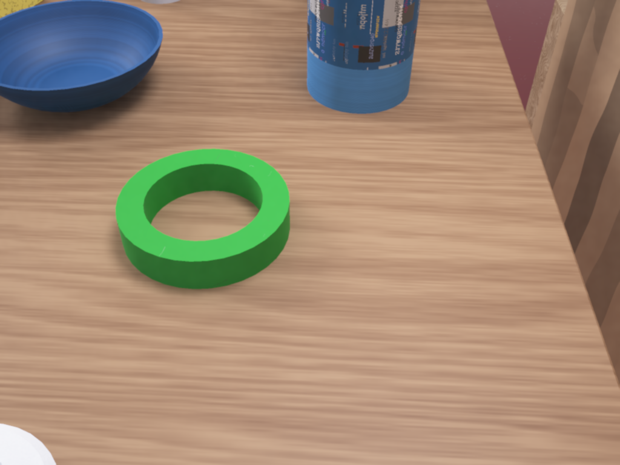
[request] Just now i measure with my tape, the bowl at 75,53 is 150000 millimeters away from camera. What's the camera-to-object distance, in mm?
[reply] It looks closer to 596 millimeters, so I'd double-check that 150000 millimeters.
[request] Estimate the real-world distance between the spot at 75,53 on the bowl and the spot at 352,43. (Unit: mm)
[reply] 259 millimeters
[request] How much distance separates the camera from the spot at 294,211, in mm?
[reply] 456 millimeters
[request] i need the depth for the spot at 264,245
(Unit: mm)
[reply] 403 millimeters
